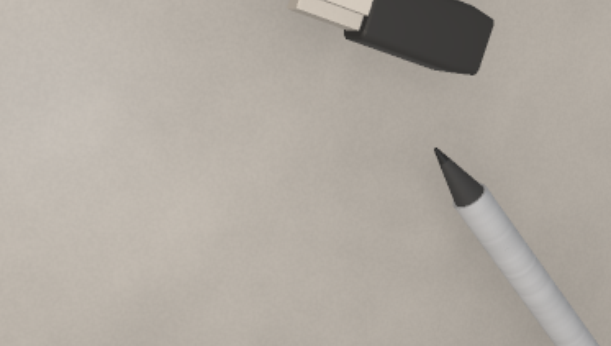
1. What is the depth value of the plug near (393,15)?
17.8 cm
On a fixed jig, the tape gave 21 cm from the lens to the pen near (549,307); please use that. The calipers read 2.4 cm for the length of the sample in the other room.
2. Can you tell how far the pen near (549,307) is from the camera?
21 cm
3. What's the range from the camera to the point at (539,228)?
21.6 cm
